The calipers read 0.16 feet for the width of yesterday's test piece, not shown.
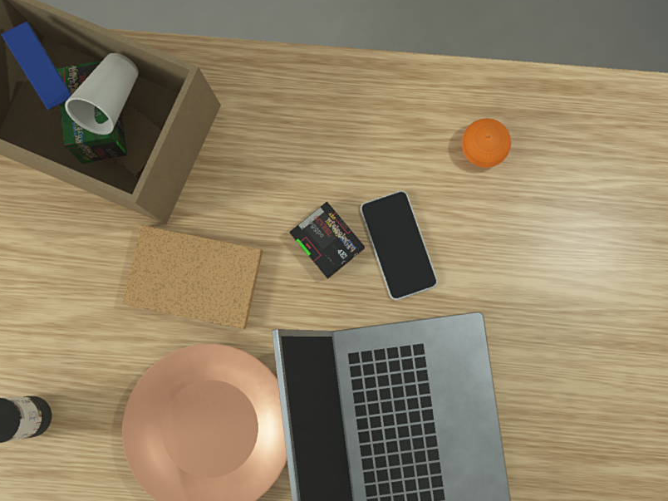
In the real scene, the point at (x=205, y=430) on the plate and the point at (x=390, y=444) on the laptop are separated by 0.9 feet, point to point.
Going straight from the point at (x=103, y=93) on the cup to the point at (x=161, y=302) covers 1 foot.
